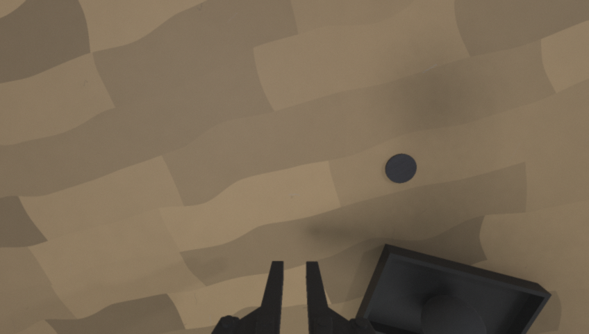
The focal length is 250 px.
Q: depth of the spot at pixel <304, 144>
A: Roughly 17.4 cm.
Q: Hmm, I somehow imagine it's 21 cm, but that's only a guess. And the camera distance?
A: I'd estimate 17.4 cm.
